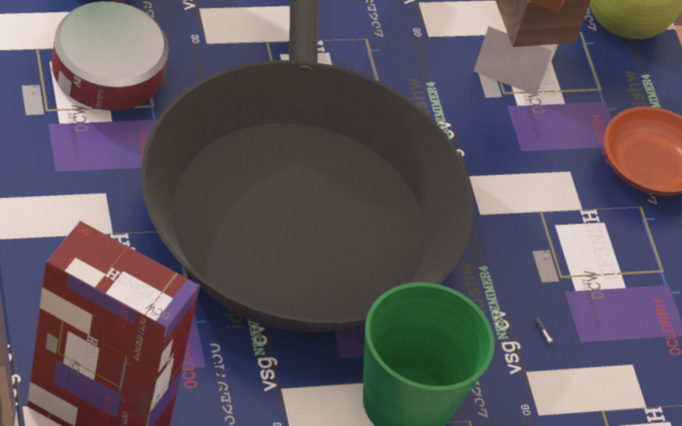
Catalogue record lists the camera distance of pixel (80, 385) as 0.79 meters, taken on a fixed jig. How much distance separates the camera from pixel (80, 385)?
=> Depth: 0.79 meters.
